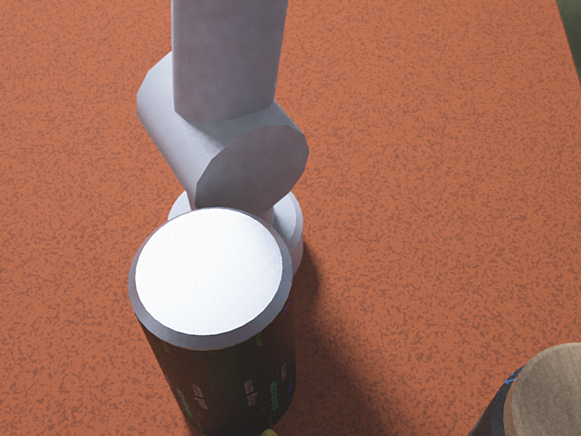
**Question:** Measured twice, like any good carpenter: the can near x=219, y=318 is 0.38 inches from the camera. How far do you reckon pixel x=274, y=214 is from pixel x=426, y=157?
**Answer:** 5.2 inches.

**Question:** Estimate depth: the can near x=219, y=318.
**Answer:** That 0.38 inches doesn't fit this picture. I'd estimate 9.3 inches.

